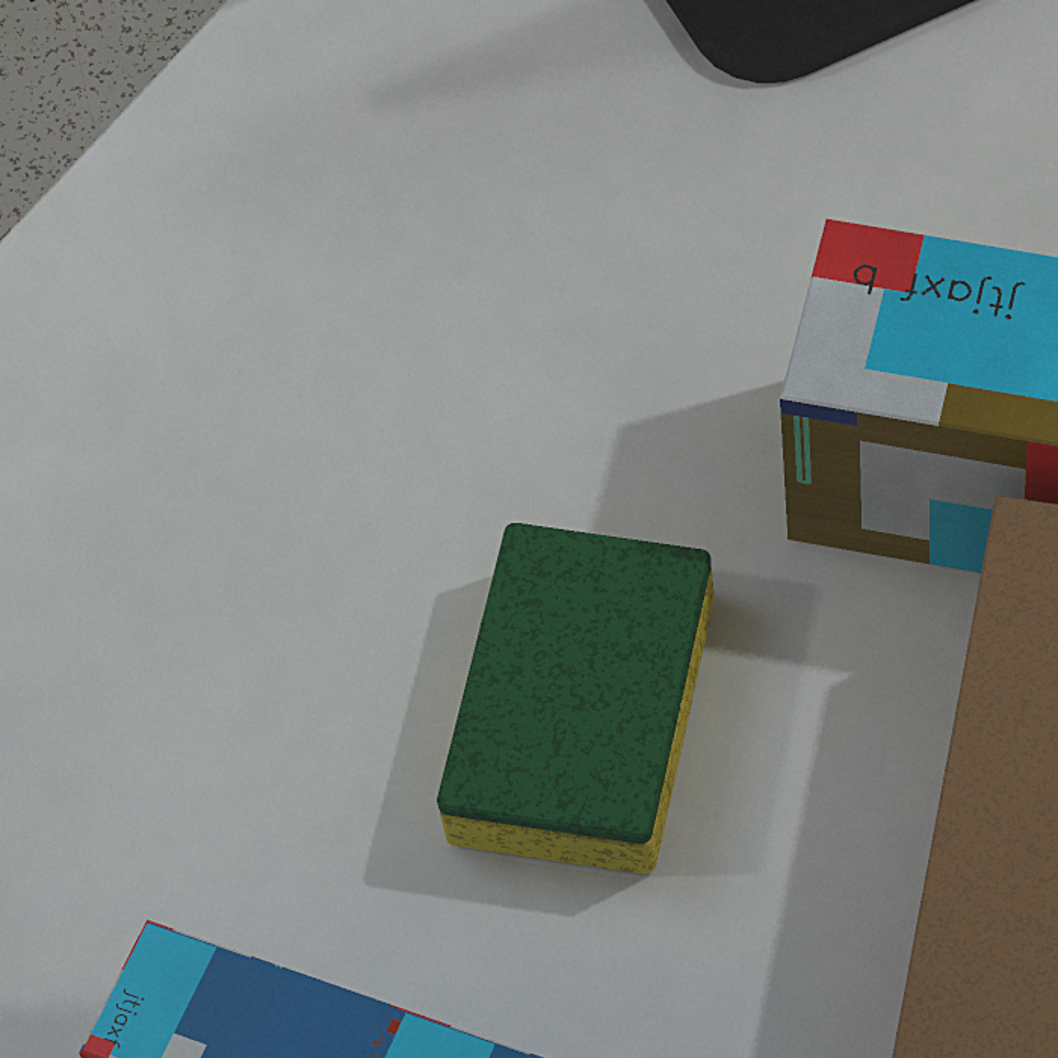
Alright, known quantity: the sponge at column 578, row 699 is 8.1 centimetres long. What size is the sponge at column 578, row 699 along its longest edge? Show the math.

Physical size ≈ 8.1 cm (your figure)
There's nothing to calculate: the length is 8.1 cm.
